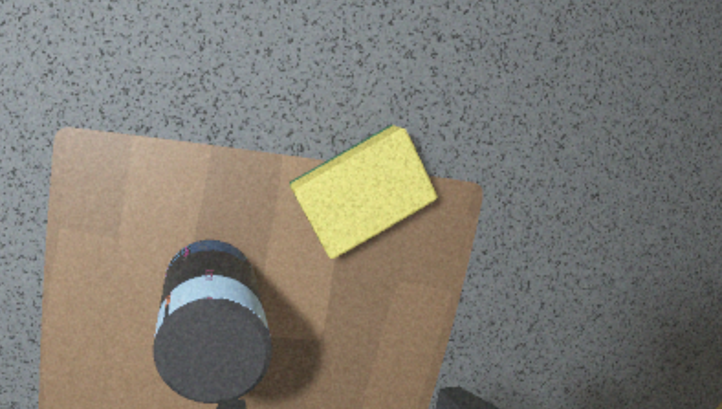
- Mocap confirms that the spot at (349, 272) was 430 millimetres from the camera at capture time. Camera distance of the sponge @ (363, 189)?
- 390 millimetres
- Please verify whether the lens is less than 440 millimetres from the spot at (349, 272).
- yes
